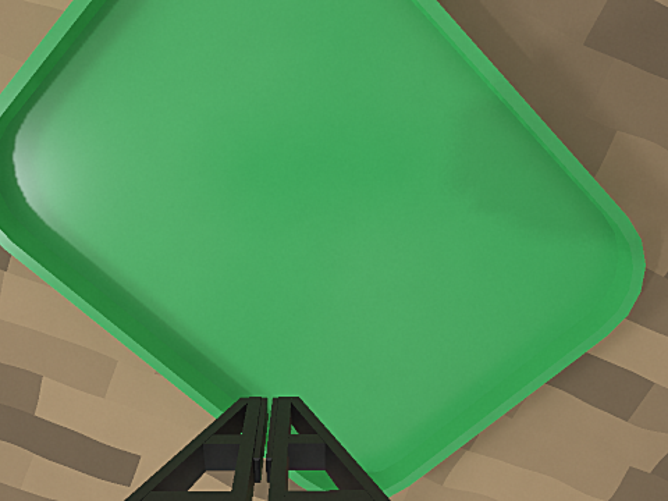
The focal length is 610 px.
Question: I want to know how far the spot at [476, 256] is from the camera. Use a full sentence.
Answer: The depth of the spot at [476, 256] is 20 cm.

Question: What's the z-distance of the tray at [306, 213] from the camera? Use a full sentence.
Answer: The tray at [306, 213] is at a depth of 19.6 cm.

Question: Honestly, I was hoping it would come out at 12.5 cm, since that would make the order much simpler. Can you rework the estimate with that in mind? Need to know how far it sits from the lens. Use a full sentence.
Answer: Relative to the camera, the tray at [306, 213] sits at a depth of 19.6 cm.

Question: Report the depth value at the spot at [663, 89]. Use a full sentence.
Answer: Along the camera's viewing axis, the spot at [663, 89] is 18.5 cm out.

